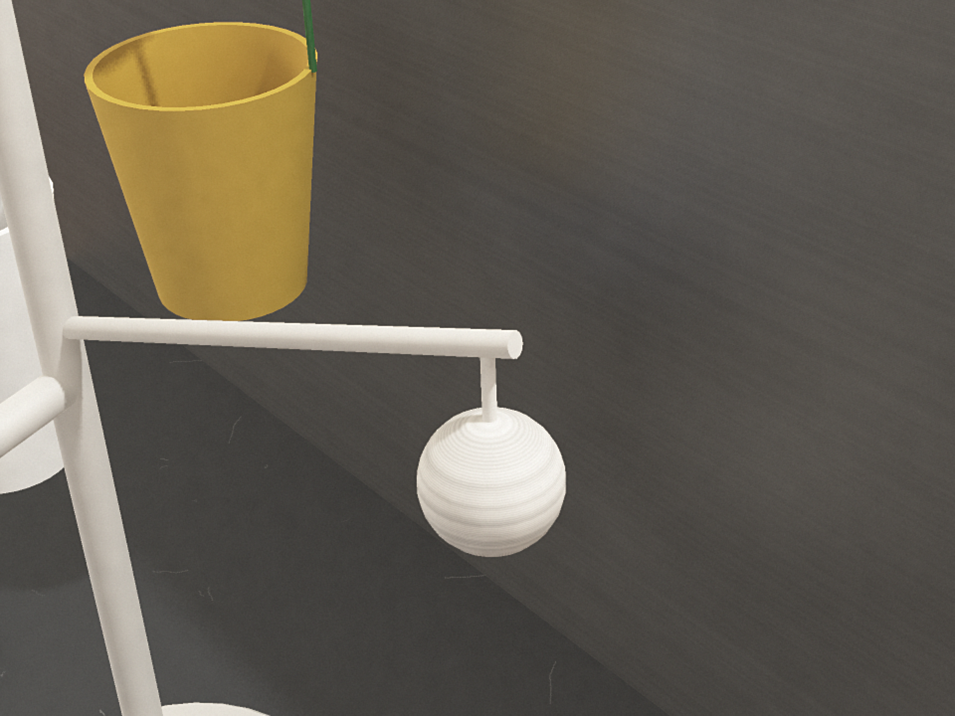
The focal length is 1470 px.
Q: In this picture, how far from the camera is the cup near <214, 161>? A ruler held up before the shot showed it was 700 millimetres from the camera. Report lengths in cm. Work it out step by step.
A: Distance = 70.0 cm (as stated)
So the depth is 70.0 cm.
